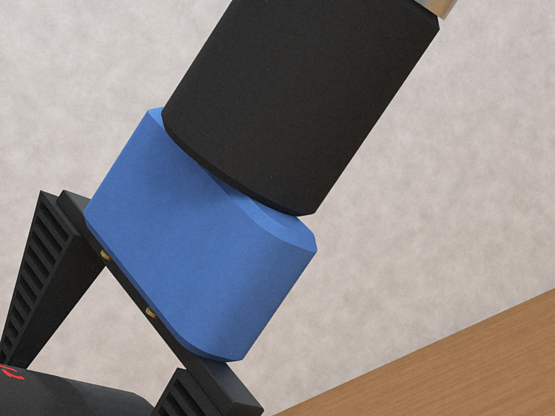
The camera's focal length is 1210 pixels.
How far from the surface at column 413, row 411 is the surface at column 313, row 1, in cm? 314.2 cm
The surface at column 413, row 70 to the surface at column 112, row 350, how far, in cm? 130.5 cm
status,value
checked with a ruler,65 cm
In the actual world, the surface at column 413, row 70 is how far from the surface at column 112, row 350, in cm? 65 cm
